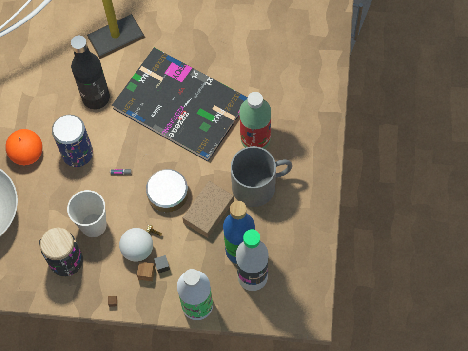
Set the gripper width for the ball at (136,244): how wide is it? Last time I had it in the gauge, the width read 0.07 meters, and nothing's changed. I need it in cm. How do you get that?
Actual size = 7.0 cm (as stated)
There's nothing to calculate: the width is 7.0 cm.
